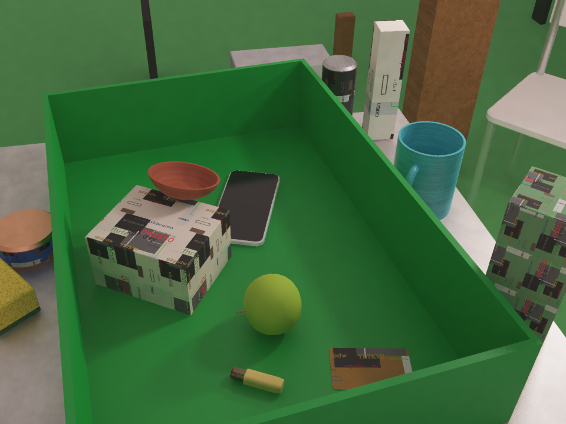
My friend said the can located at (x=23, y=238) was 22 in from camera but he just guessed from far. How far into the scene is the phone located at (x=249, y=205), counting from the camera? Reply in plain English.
34 in.

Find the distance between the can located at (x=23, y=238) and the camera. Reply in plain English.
It's 30.1 in away.

